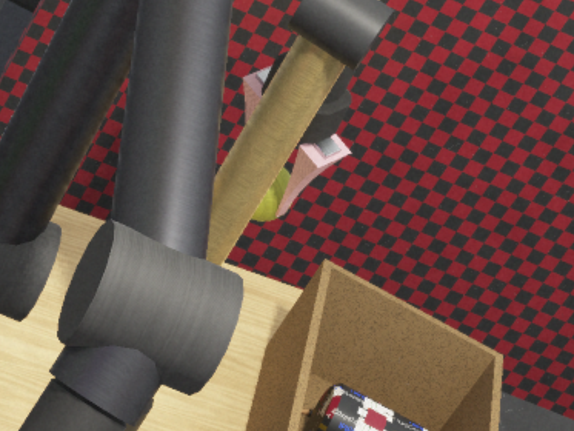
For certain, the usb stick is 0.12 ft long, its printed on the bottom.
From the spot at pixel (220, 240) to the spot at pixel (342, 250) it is 2.7 ft.
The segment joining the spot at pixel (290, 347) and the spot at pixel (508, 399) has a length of 1.2 ft.
